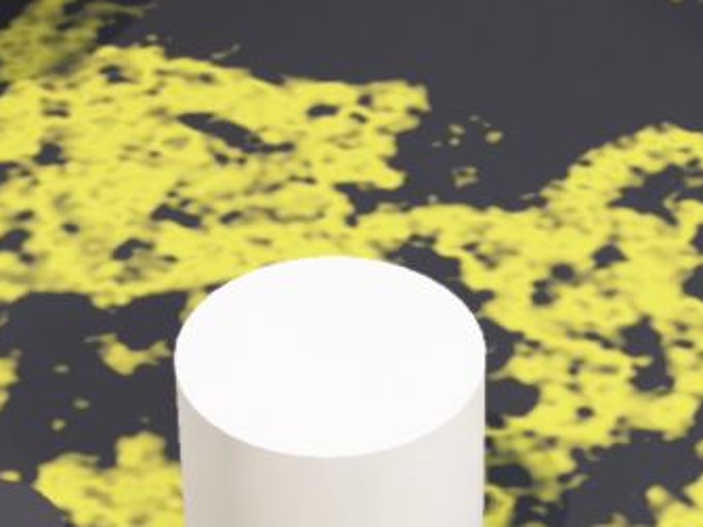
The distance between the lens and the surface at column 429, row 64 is 531 millimetres.
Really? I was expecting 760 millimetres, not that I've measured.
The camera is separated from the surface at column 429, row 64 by 531 millimetres.
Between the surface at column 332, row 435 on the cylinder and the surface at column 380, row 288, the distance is 29 millimetres.
